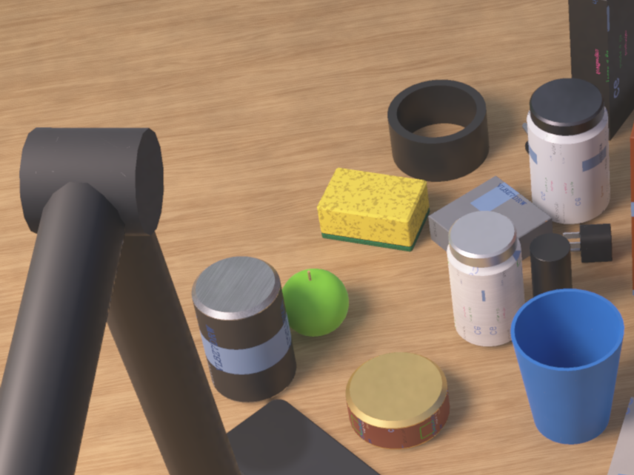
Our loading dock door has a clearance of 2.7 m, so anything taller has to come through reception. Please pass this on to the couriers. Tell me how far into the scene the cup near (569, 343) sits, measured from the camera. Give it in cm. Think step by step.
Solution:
Real size: about 12.5 cm
Edge pixels: (548, 439), (574, 289)
Size in the image = sqrt((574 - 548)^2 + (439 - 289)^2) = 152 px
Focal length: about 1980 px
Depth = focal length * real size / size in the image = 1980 * 12.5 / 152 = 162.8 cm
